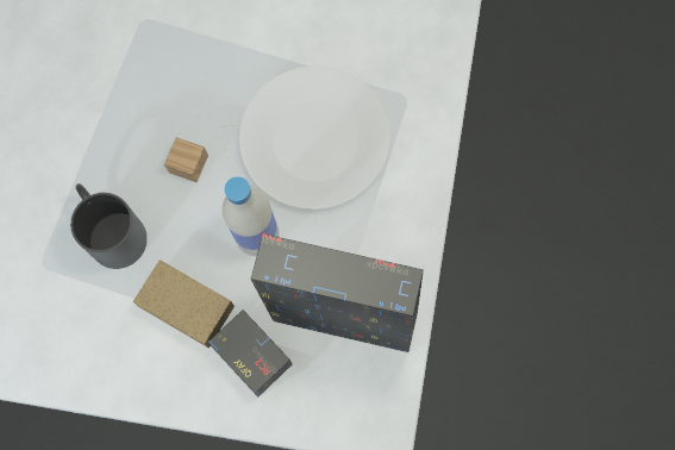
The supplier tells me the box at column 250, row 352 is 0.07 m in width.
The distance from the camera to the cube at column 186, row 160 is 1.87 m.
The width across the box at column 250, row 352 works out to 0.07 m.
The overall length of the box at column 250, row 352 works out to 0.11 m.
